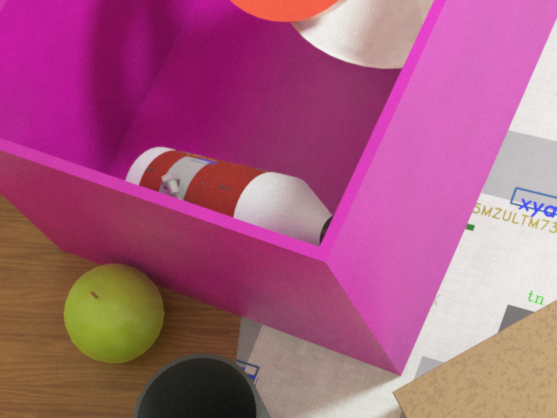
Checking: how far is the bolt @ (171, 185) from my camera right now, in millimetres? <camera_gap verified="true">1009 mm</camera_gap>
1009
